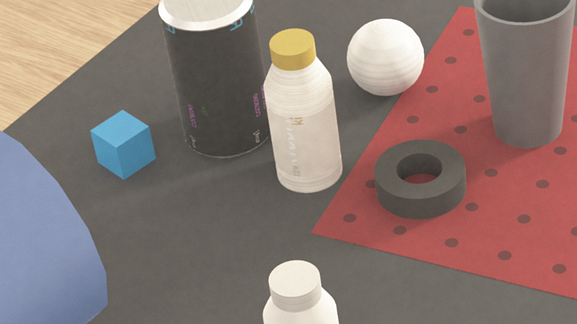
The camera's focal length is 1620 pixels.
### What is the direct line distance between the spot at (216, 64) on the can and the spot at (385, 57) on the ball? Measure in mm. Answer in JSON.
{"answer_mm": 131}

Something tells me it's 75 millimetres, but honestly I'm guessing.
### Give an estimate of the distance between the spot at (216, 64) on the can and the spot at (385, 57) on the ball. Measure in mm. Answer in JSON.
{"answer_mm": 131}

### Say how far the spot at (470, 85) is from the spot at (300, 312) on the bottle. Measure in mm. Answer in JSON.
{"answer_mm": 330}

